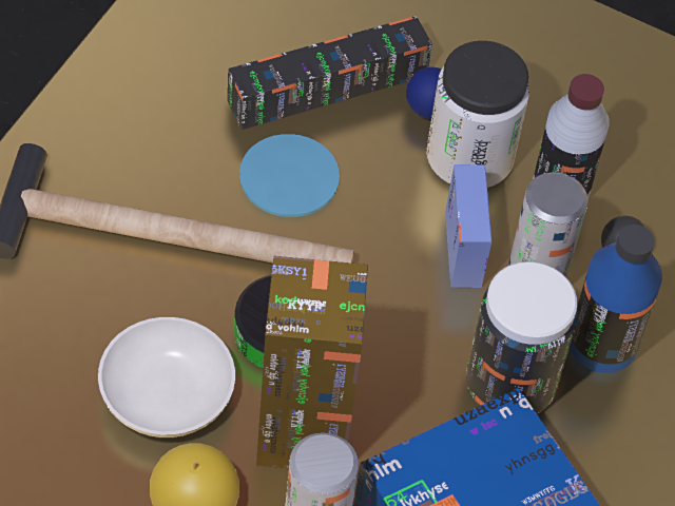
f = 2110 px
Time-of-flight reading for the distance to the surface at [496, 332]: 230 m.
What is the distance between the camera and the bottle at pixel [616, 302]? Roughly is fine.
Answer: 1.7 m
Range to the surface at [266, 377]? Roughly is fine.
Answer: 1.6 m
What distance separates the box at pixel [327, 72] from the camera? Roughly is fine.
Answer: 1.9 m
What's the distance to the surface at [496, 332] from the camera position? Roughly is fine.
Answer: 230 m can't be right. It looks like about 1.7 m.
